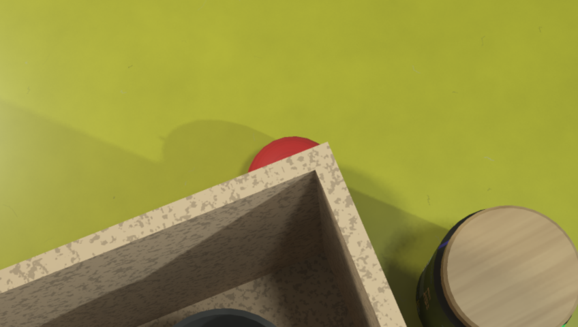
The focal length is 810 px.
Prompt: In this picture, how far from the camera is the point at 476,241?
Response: roughly 438 mm

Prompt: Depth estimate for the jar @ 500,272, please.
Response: roughly 433 mm

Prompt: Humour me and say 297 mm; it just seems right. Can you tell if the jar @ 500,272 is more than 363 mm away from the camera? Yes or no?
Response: yes

